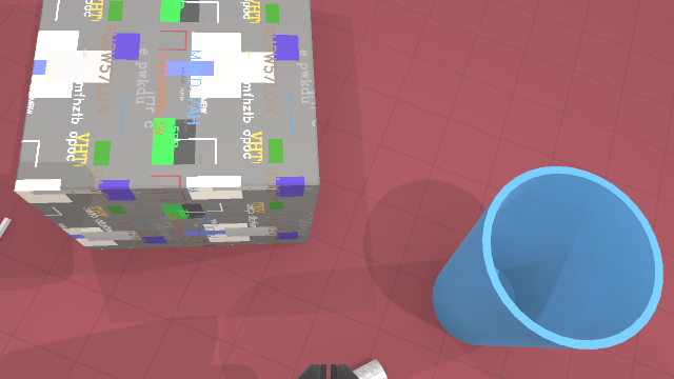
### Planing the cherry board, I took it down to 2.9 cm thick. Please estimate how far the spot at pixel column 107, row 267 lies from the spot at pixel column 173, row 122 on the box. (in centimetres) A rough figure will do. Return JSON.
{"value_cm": 11}

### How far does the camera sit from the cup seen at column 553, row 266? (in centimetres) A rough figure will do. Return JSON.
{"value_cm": 26}

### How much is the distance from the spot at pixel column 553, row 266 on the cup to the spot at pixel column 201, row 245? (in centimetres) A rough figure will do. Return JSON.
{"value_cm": 18}

